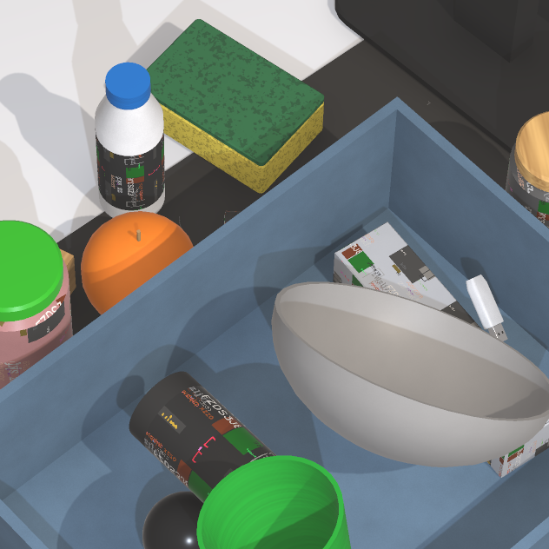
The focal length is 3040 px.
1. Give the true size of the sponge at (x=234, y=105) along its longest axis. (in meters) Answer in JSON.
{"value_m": 0.12}
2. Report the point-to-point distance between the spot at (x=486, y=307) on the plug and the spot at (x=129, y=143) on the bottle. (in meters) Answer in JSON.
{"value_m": 0.26}
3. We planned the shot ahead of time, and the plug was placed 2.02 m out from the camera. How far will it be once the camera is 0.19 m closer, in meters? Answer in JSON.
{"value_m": 1.83}
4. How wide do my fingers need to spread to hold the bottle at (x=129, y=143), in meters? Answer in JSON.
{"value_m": 0.05}
